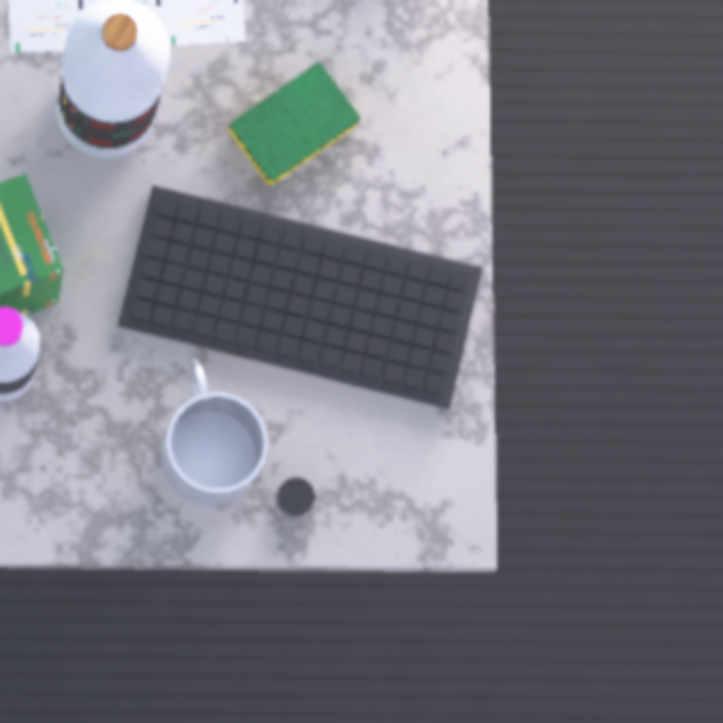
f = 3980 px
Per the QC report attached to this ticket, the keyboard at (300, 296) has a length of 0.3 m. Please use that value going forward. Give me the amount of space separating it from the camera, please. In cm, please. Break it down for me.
Actual size = 30.0 cm (as stated)
Edges: (137, 255), (465, 338)
Apparent size = √((465 − 137)² + (338 − 255)²) = 338 px
Depth = focal length × actual size / apparent size = 3980 × 30.0 / 338 = 353.3 cm
